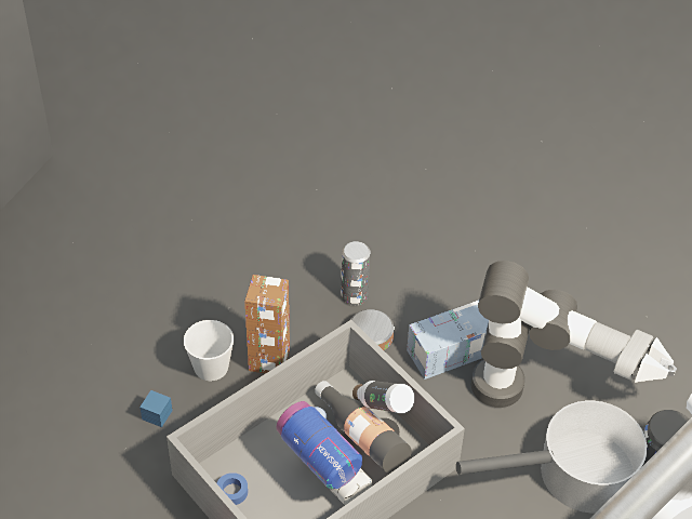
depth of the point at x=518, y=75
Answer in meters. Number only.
3.04
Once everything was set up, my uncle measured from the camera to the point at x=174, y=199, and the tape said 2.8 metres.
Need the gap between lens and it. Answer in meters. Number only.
2.8
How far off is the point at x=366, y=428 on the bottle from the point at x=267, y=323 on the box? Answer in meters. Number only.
0.26
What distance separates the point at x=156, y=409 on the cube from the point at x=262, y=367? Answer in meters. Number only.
0.22
